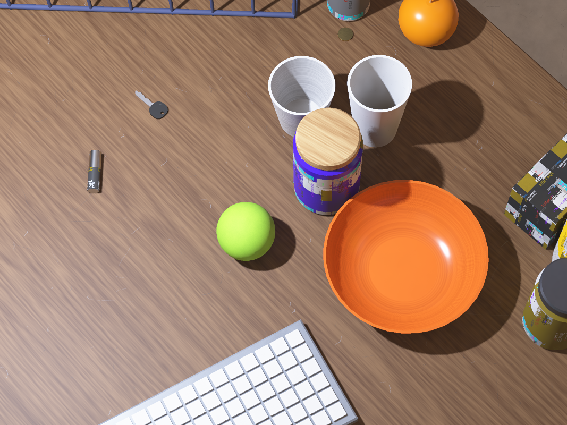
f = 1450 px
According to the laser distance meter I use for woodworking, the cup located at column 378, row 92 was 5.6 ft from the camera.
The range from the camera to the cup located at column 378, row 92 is 5.6 ft.
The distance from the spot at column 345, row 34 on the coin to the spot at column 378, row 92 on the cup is 0.4 ft.
